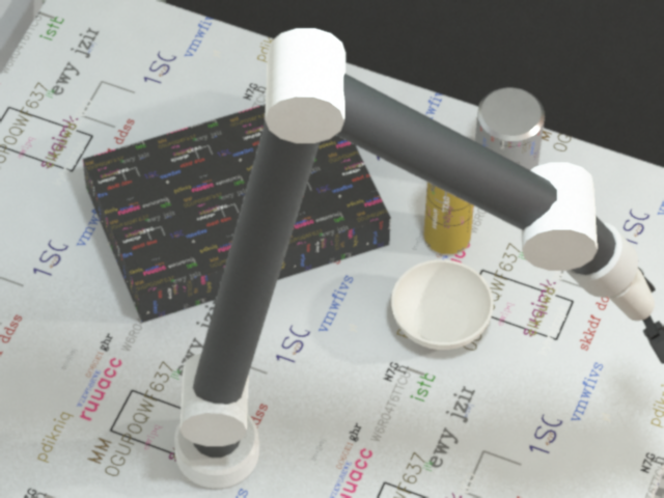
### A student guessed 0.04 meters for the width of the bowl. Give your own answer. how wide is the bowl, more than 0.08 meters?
Yes.

